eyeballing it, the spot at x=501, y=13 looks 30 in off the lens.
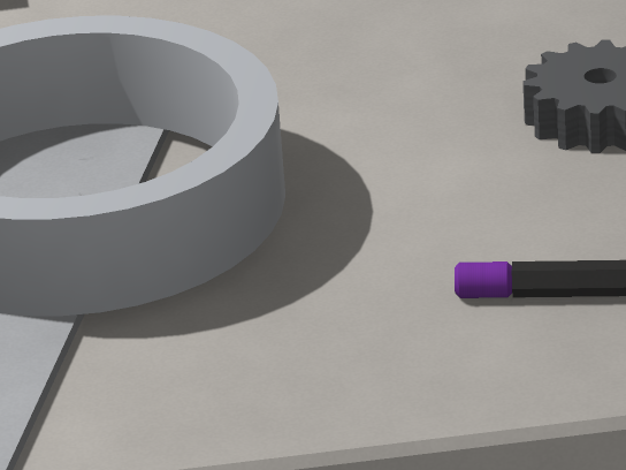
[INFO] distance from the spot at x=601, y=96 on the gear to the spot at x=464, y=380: 4.2 in.
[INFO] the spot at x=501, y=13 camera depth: 33 in.
